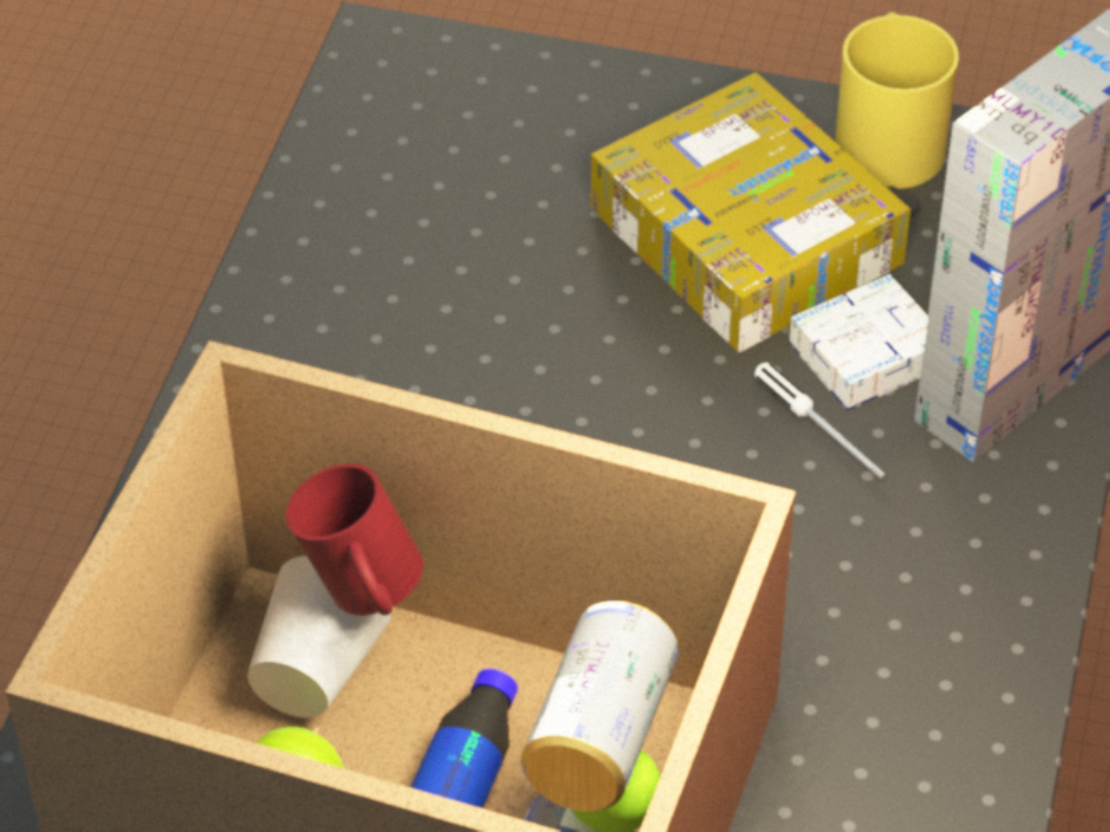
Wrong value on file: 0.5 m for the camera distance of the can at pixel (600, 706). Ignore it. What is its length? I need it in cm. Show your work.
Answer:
Distance from the camera ≈ 177.2 cm
Endpoints: (560, 805), (639, 607)
Size in the image = √((639 - 560)² + (805 - 607)²) = 213 px
Focal length ≈ 2900 px
Physical size = distance from the camera × size in the image / focal length = 177.2 × 213 / 2900 = 13.0 cm
